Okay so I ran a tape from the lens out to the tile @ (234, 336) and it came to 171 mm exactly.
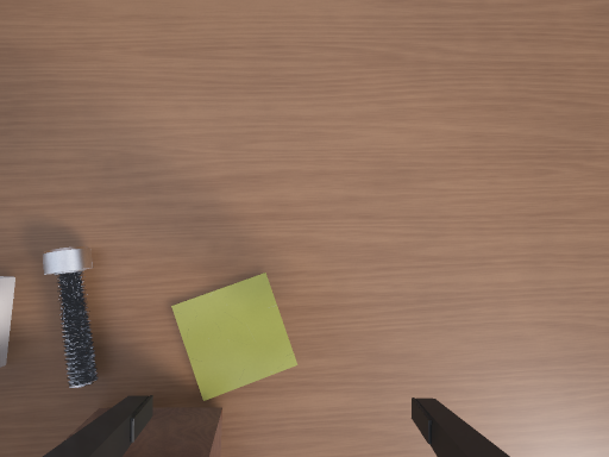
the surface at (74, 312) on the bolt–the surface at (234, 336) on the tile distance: 61 mm
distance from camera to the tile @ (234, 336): 171 mm
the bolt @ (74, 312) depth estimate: 157 mm
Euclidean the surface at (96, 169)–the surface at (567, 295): 211 mm
